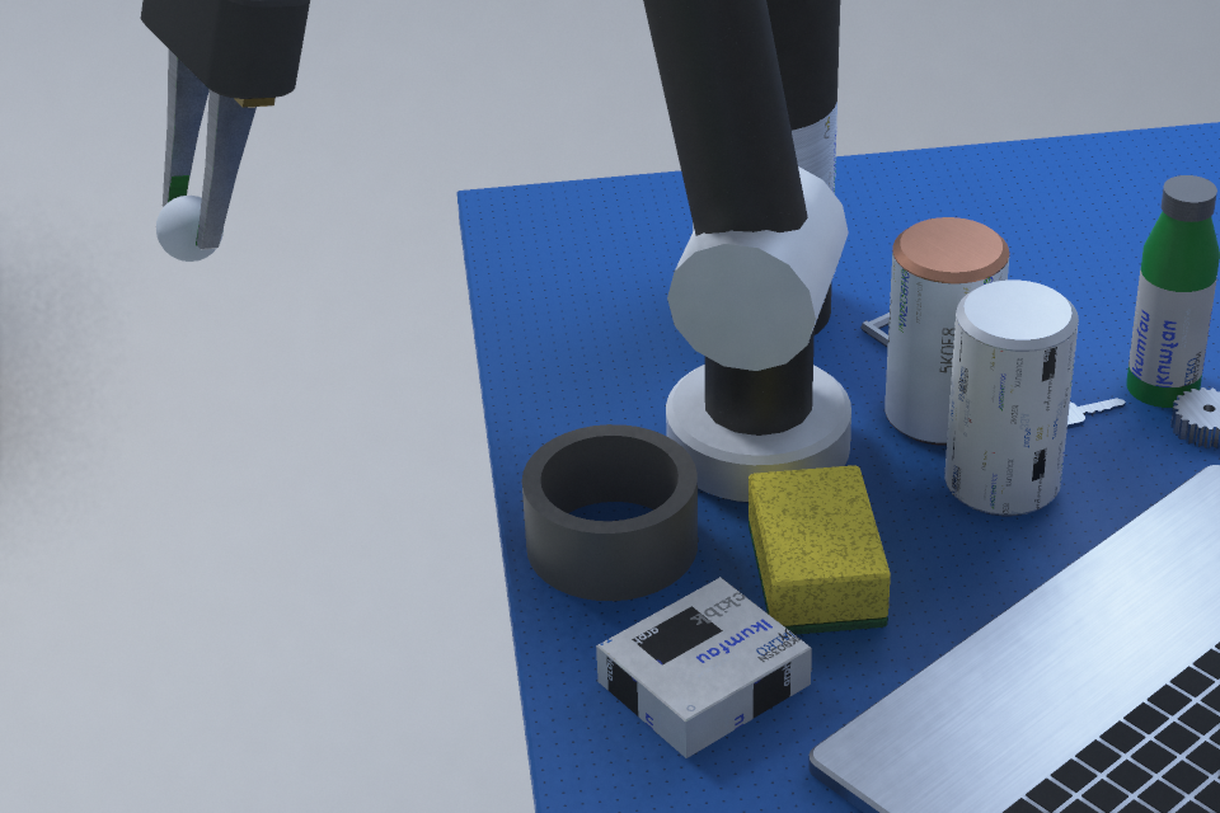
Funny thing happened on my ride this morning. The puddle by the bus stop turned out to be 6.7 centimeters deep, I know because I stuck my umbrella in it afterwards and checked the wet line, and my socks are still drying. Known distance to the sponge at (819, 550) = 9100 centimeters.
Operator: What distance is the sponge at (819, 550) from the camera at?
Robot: It looks closer to 122.4 centimeters, so I'd double-check that 9100 centimeters.
